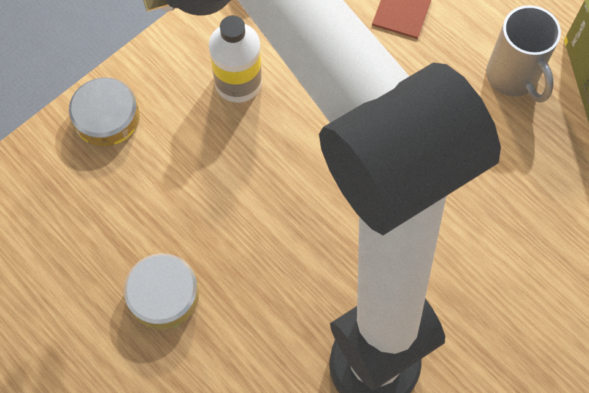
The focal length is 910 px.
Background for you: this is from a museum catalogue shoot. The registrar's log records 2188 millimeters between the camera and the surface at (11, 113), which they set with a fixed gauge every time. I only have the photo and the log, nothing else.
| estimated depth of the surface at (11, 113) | 2188 millimeters. |
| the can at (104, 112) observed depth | 1223 millimeters. |
